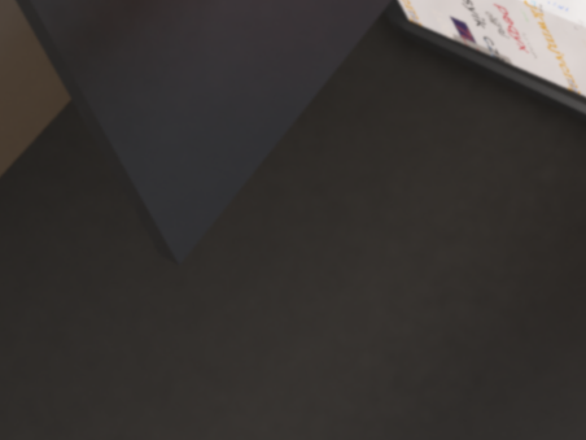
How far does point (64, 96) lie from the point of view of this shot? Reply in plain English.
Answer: Estimated at 1.54 meters.
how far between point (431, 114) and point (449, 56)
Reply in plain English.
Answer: Looks like 0.02 meters.
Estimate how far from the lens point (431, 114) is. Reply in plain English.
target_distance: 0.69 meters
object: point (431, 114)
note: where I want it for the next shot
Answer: Close to 1.39 meters.
